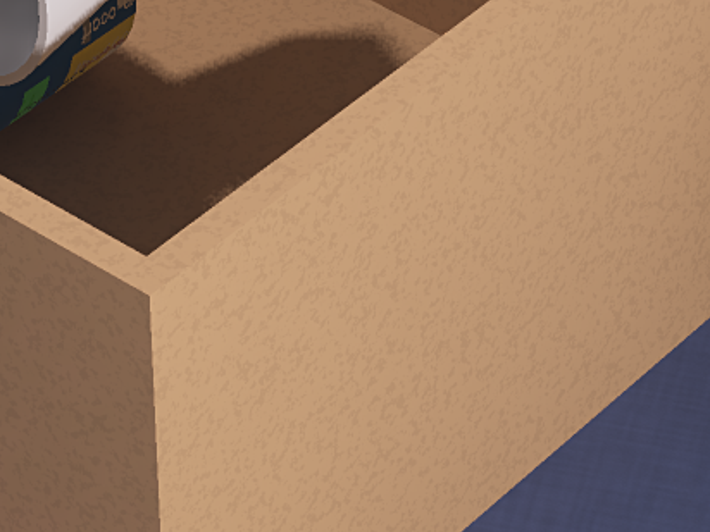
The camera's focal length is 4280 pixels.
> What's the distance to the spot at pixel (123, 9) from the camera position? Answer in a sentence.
In camera coordinates, the spot at pixel (123, 9) has a depth of 131.3 cm.
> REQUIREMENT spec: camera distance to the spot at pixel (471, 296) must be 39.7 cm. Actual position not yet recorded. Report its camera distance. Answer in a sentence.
The spot at pixel (471, 296) is at a depth of 114.4 cm.
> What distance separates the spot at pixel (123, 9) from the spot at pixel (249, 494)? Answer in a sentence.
The Euclidean distance from the spot at pixel (123, 9) to the spot at pixel (249, 494) measures 26 cm.
